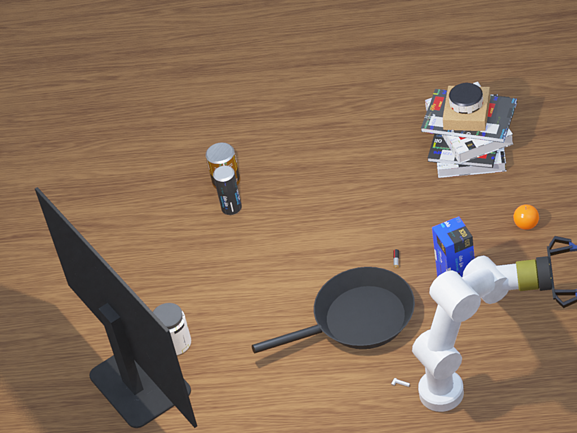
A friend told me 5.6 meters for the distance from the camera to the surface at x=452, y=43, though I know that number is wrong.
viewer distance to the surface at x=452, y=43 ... 4.77 meters
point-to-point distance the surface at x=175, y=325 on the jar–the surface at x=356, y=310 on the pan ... 0.44 meters
